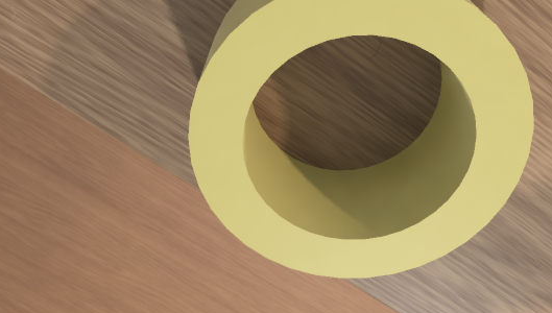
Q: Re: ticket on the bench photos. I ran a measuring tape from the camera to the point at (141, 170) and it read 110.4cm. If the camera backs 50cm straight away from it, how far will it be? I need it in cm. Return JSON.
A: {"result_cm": 160.4}
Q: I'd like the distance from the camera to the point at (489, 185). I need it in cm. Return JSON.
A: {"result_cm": 19.9}
